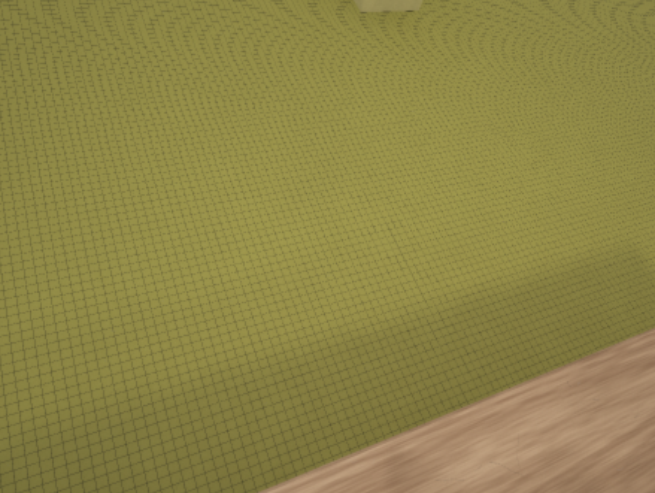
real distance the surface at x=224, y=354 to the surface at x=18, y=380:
45.4 cm
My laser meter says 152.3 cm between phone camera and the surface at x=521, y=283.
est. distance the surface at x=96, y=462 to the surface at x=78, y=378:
19.9 cm
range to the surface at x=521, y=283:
152.3 cm
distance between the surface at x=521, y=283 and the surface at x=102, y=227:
127.2 cm
